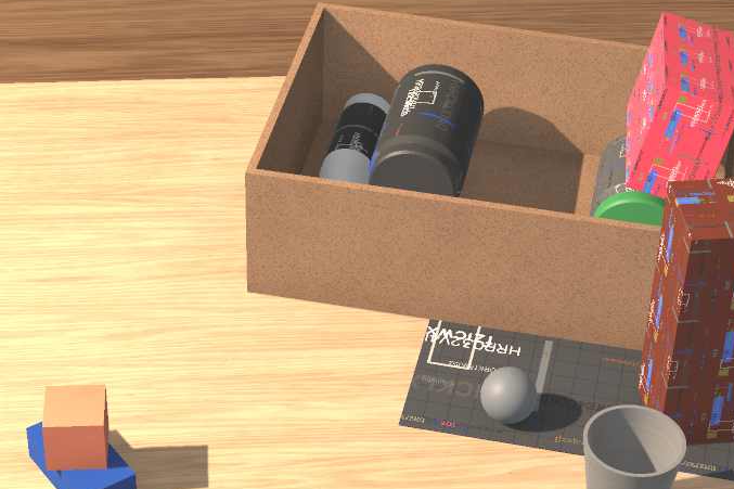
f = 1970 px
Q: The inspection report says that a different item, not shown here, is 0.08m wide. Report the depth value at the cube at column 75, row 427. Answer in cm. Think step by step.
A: Real size ≈ 4.6 cm
Endpoints: (42, 428), (108, 426)
Size in pixels = √((108 - 42)² + (428 - 426)²) = 66 px
Depth = focal length × real size / size in pixels = 1970 × 4.6 / 66 = 137.3 cm
